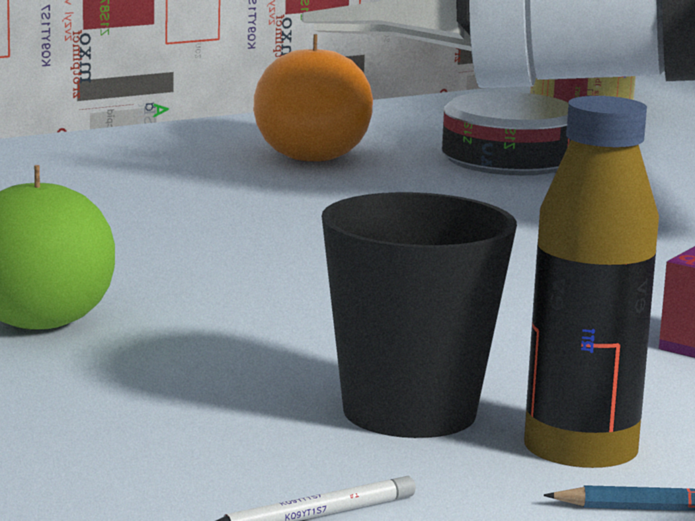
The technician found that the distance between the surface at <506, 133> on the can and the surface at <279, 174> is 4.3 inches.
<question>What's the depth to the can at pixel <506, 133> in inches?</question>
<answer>36.6</answer>
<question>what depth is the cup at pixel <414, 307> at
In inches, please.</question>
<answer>23.8</answer>
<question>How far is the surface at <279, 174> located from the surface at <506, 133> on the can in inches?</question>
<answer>4.3</answer>
